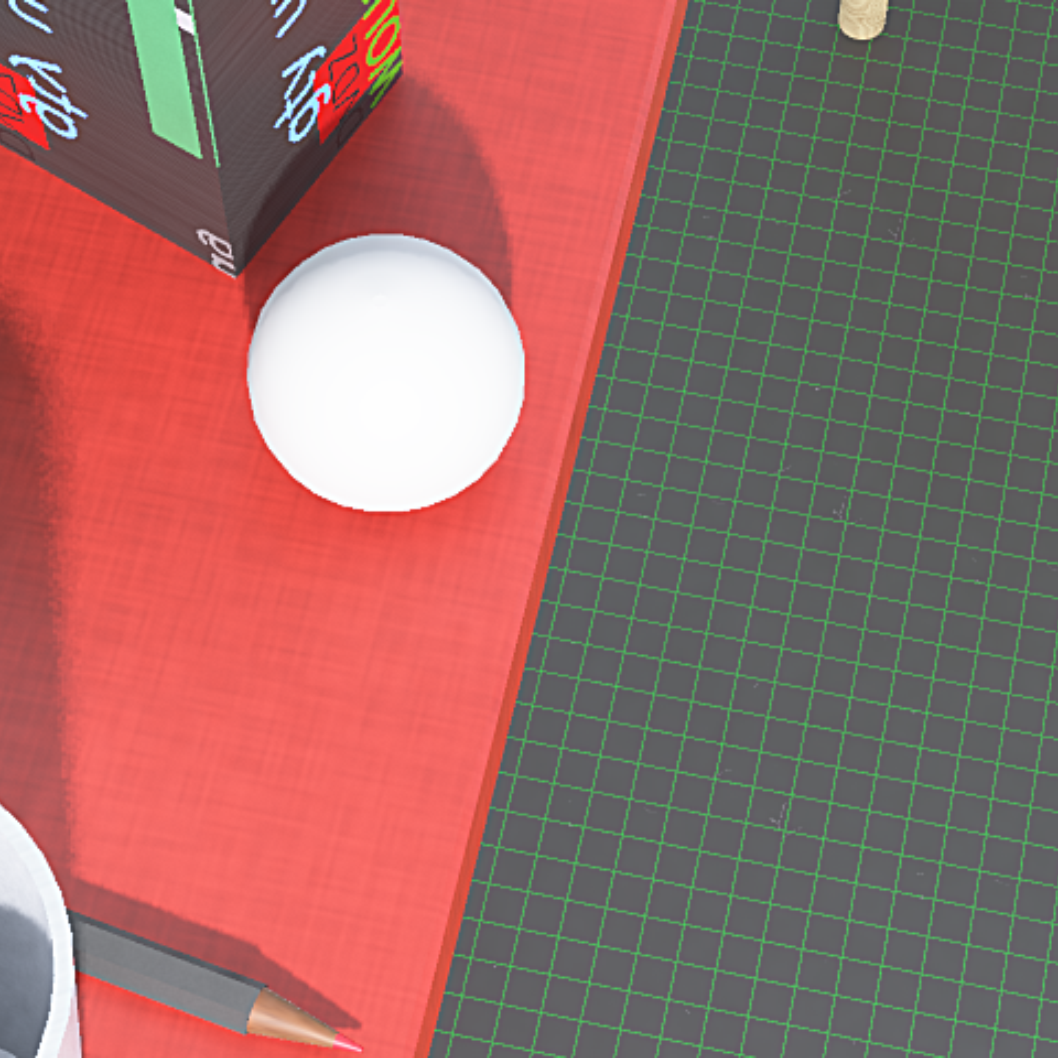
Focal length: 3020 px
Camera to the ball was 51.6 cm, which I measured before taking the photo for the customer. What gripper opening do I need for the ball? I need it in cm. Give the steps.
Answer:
Depth = 51.6 cm (your figure)
Edge pixels: (247, 372), (523, 372)
Size in the image = 523 − 247 = 276 px
Actual size = depth × size in the image ÷ focal length = 51.6 × 276 ÷ 3020 = 4.7 cm
